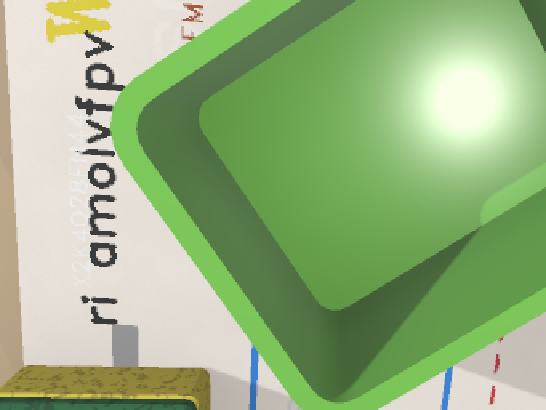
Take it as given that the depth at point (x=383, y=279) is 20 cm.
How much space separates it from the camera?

20 cm.

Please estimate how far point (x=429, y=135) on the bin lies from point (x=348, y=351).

About 7 cm.

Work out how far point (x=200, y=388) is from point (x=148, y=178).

About 8.9 cm.

